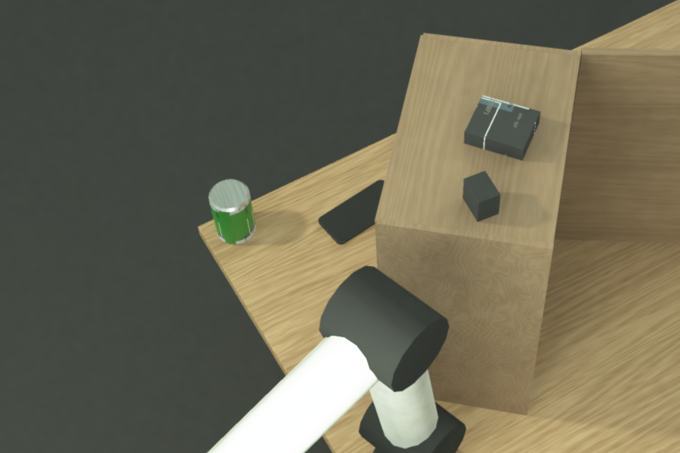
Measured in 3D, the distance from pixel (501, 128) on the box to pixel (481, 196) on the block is 0.14 metres.
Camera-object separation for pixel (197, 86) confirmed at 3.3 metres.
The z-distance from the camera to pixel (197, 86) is 3.3 metres.
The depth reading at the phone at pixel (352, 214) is 2.07 metres.
